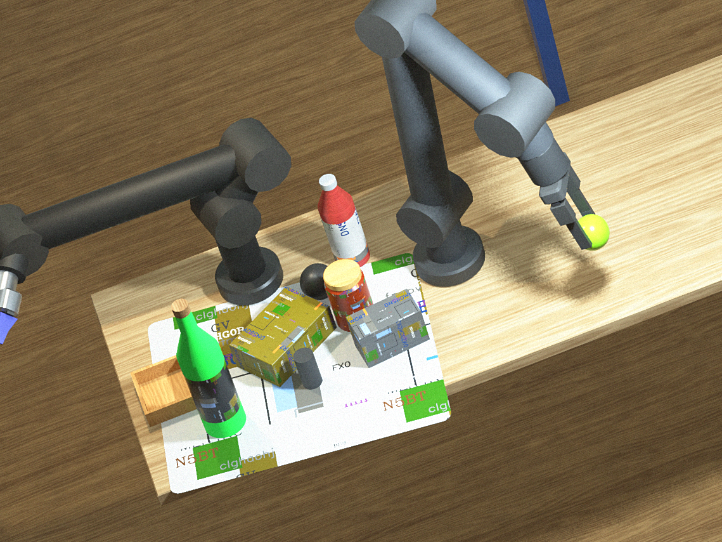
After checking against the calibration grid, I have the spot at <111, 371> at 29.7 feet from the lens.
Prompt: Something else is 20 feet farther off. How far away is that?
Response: 49.7 feet

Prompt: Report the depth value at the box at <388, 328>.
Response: around 24.4 feet

